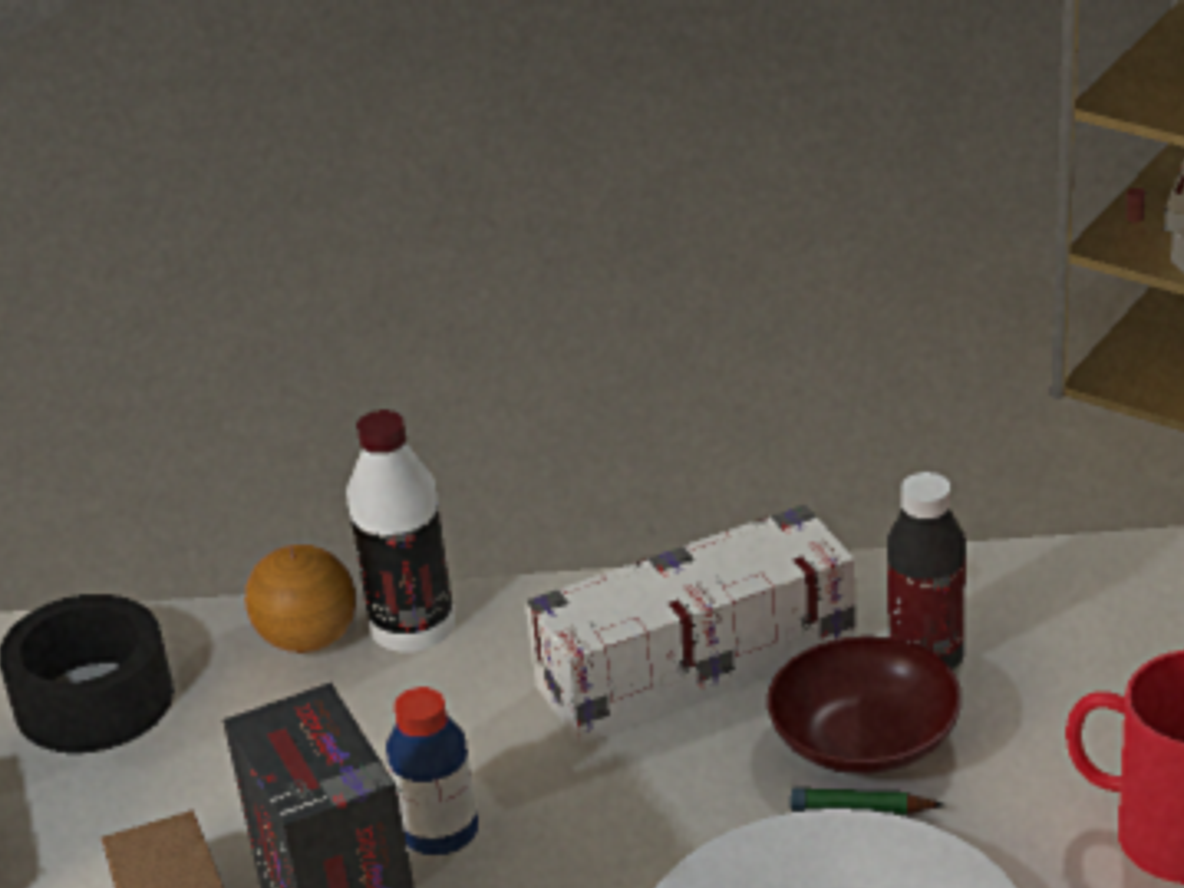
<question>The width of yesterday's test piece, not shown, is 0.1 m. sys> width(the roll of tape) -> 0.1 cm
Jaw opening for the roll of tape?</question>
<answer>About 0.1 m, going by the photo. Is 0.1 cm a typo?</answer>
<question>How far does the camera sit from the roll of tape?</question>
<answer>1.78 m</answer>
